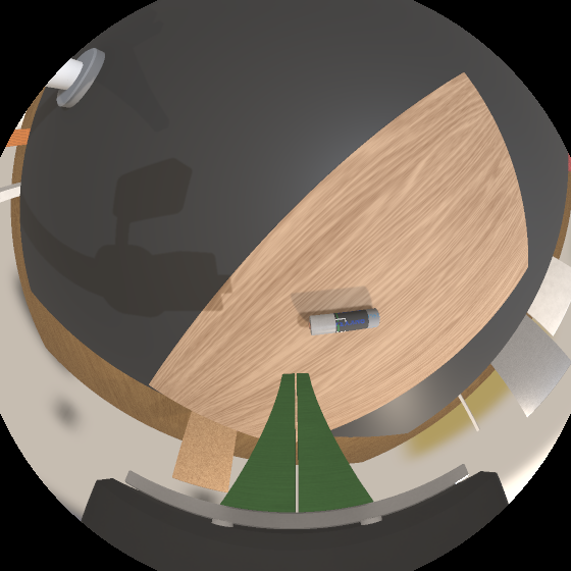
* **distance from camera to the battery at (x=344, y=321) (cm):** 16
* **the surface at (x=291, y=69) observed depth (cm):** 8
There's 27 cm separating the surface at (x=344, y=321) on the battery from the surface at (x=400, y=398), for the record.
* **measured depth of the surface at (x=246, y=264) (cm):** 17
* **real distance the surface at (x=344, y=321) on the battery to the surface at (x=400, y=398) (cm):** 27
